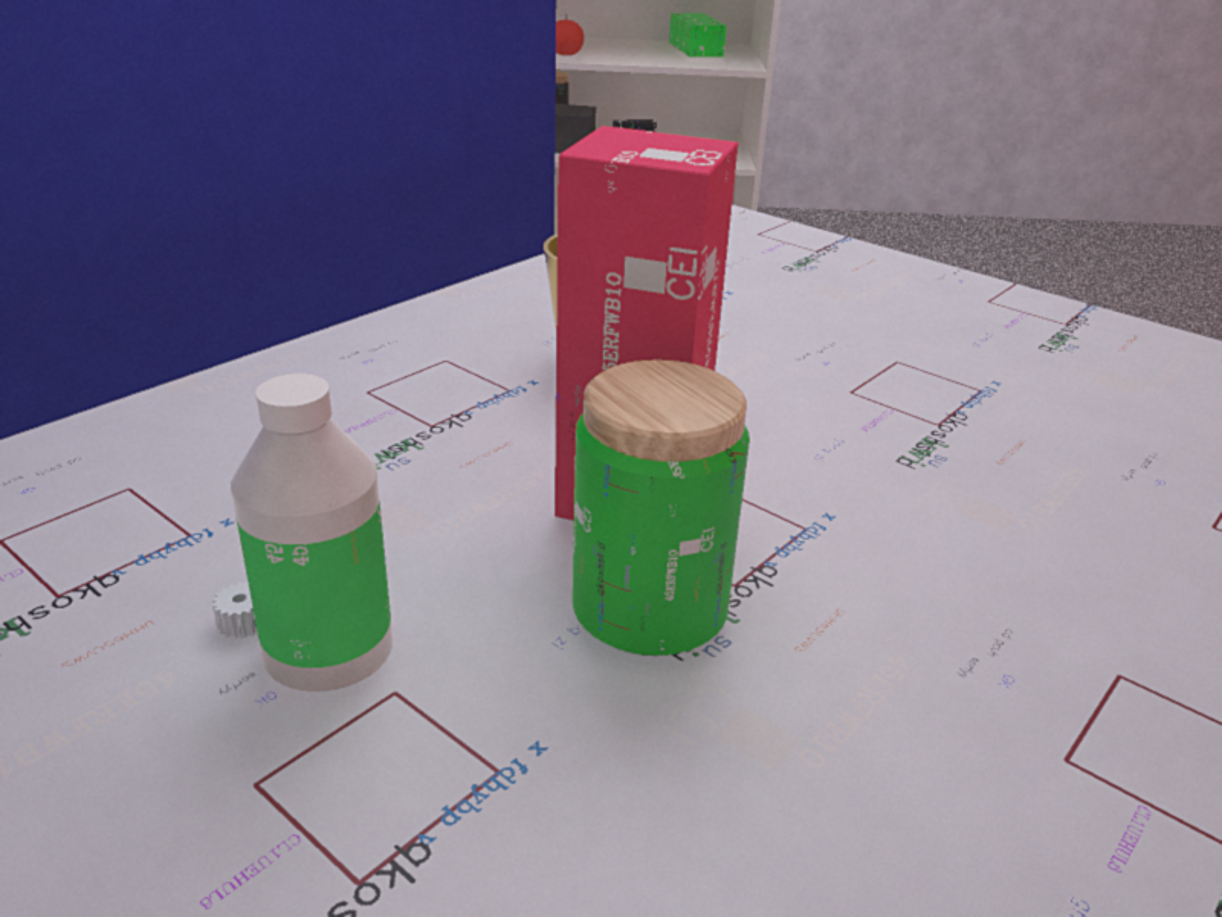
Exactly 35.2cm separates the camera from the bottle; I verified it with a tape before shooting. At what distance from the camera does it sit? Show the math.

Depth ≈ 35.2 cm (your figure)
No estimate is needed, so the answer is 35.2 cm.
